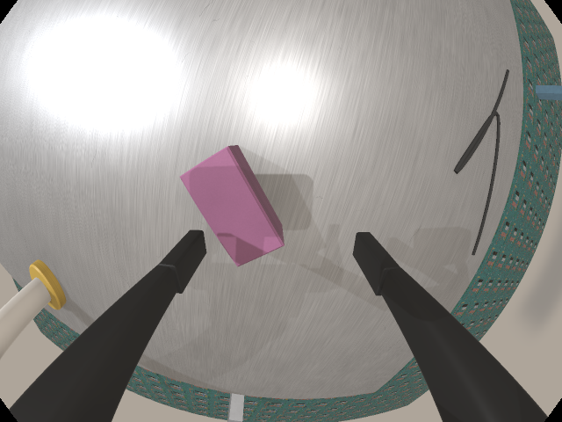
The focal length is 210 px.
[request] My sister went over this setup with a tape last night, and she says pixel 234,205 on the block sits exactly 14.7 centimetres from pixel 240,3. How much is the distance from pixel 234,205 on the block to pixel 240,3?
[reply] 14.7 centimetres
